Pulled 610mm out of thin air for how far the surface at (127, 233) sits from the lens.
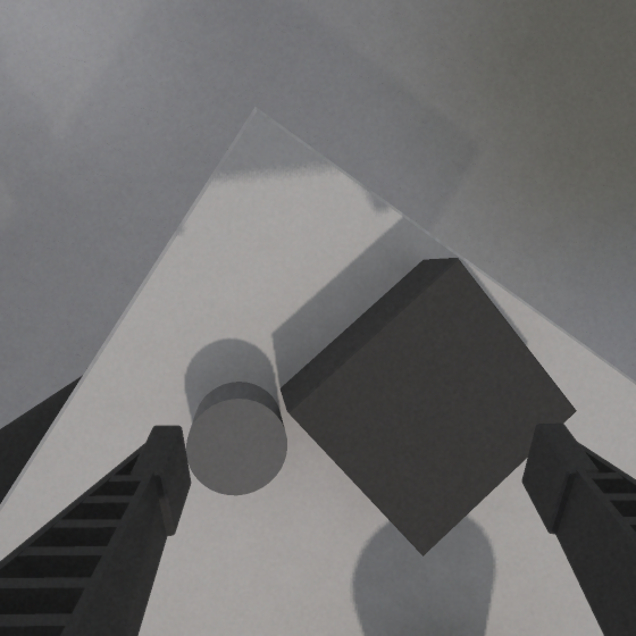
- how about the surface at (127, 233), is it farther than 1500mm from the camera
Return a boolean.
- false
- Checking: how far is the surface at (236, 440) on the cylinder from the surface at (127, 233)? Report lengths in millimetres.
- 939mm
